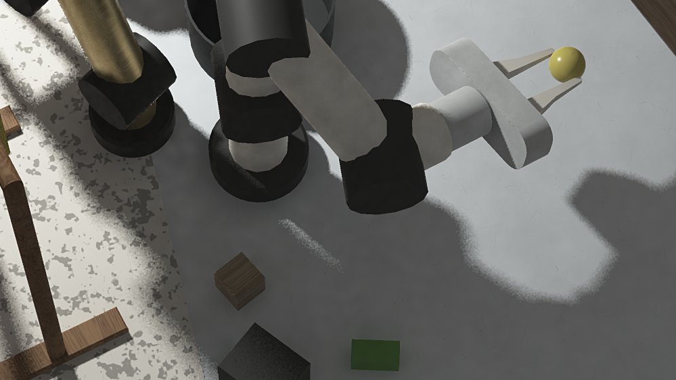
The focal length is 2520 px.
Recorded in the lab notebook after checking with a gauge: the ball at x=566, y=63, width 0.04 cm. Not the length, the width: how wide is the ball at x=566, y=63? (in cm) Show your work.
0.04 cm can't be right, so I'll go by the picture.
Depth ≈ 270.9 cm
Edges: (550, 69), (584, 57)
Apparent span = sqrt((584 - 550)^2 + (69 - 57)^2) = 36 px
True span = depth * apparent span / focal length = 270.9 * 36 / 2520 = 3.9 cm
